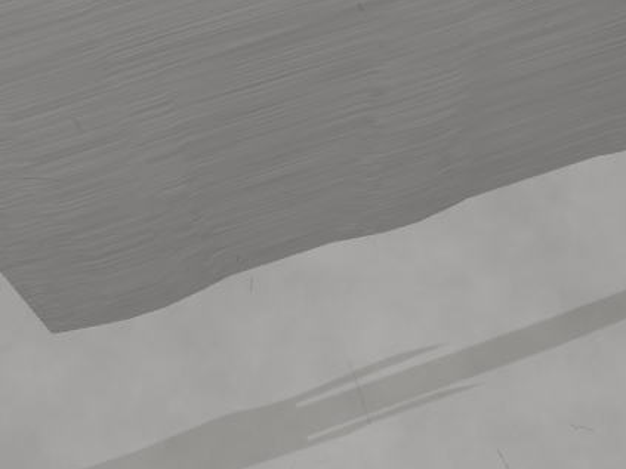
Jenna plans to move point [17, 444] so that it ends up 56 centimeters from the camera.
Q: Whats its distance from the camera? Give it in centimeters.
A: 53.3
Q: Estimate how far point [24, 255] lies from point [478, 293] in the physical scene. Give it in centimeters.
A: 34.2
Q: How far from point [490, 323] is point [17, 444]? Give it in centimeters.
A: 25.4
